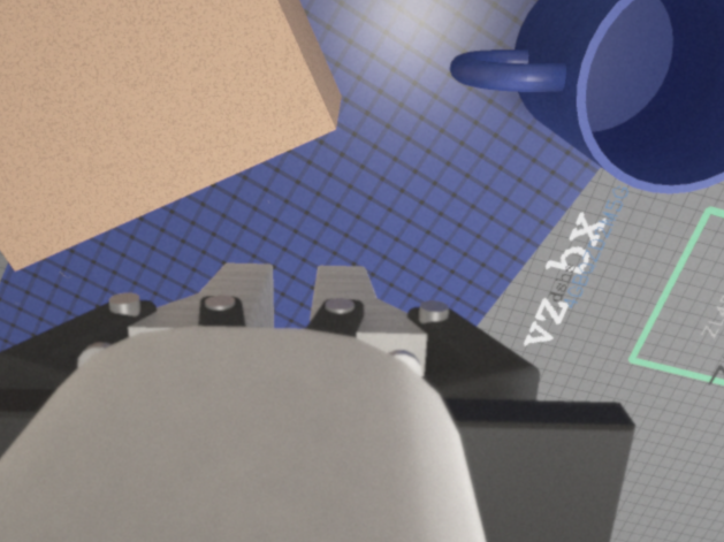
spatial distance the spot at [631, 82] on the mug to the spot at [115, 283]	28.5 centimeters
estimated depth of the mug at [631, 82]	30.2 centimeters
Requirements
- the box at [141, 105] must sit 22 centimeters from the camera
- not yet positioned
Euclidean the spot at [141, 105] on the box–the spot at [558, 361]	26.5 centimeters
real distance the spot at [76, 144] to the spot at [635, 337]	30.5 centimeters
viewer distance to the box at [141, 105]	22.9 centimeters
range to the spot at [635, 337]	36.4 centimeters
